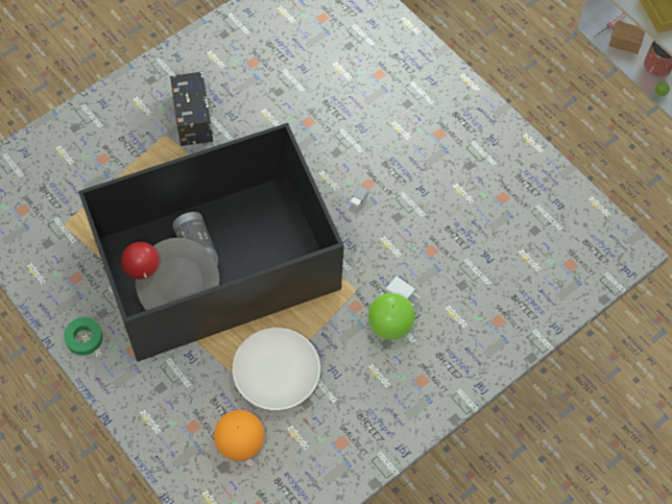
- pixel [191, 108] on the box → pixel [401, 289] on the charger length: 0.52 meters.
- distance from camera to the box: 2.2 meters.
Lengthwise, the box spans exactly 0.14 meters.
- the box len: 0.14 meters.
